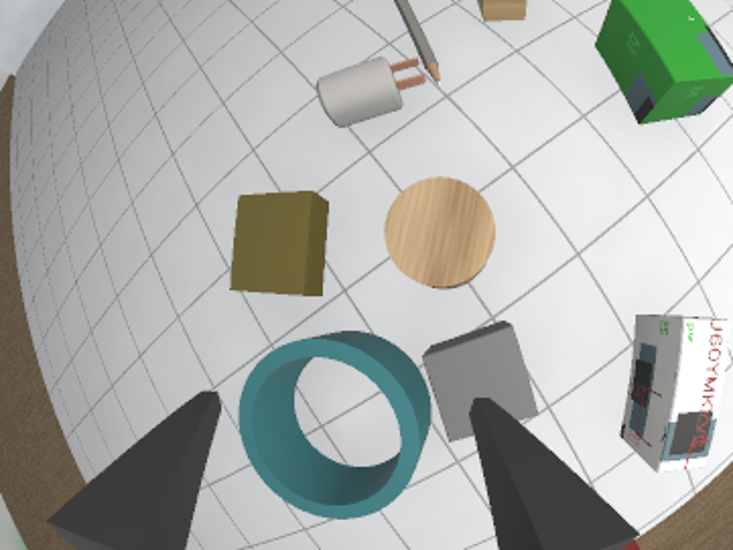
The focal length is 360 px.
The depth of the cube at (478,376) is 0.145 m.
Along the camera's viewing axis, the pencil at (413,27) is 0.198 m out.
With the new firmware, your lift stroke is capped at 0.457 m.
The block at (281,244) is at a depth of 0.194 m.
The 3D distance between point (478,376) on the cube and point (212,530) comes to 0.253 m.
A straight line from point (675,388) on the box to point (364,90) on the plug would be 0.208 m long.
